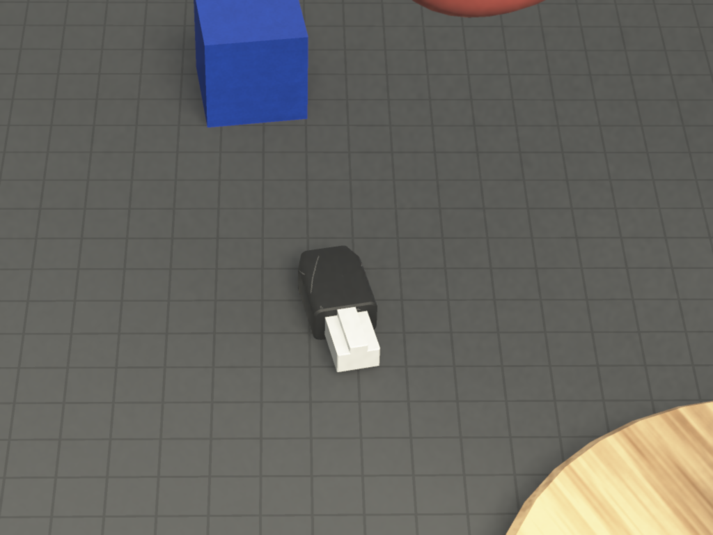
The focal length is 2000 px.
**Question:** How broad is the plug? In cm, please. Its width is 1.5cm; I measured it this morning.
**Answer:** It's 1.5cm.

